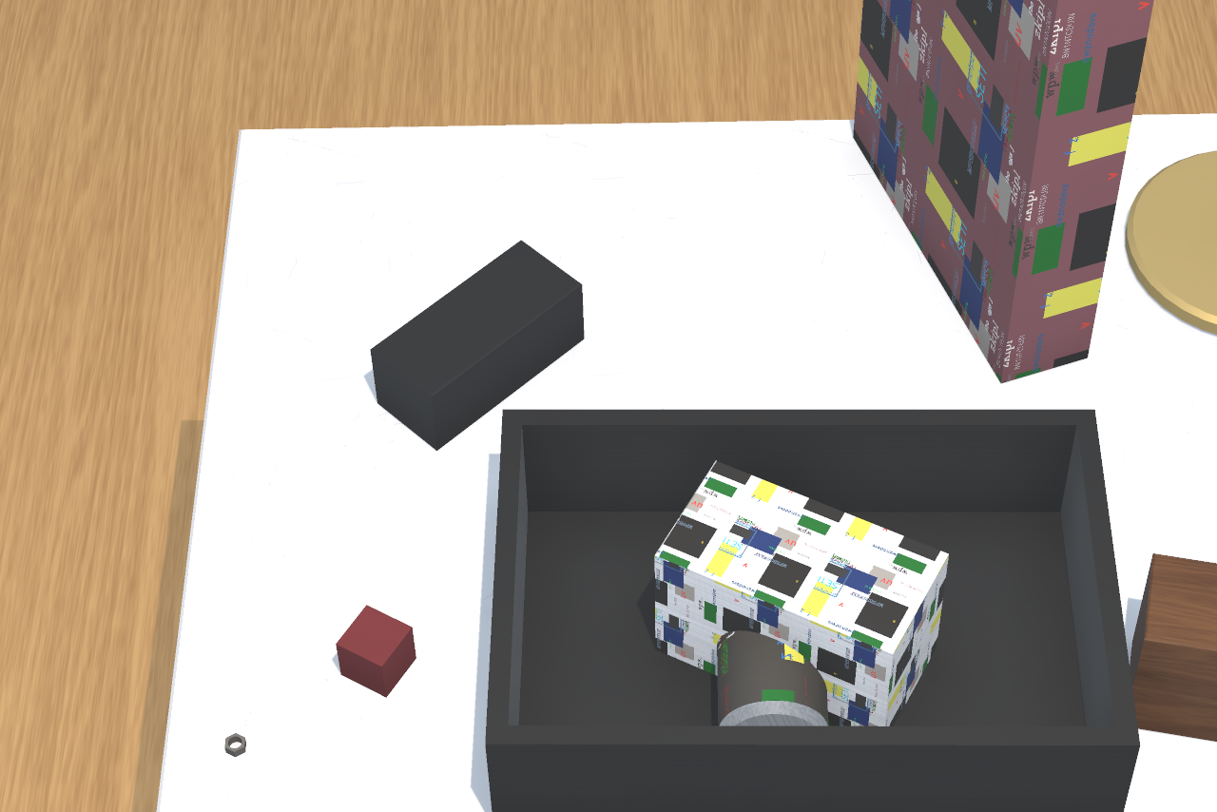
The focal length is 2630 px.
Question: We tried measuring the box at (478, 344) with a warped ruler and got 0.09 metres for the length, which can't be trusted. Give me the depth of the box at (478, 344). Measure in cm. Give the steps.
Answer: True span ≈ 12.2 cm
Edges: (388, 411), (568, 275)
Span in the image = √((568 − 388)² + (411 − 275)²) = 226 px
Depth = focal length × true span ÷ span in the image = 2630 × 12.2 ÷ 226 = 142.0 cm
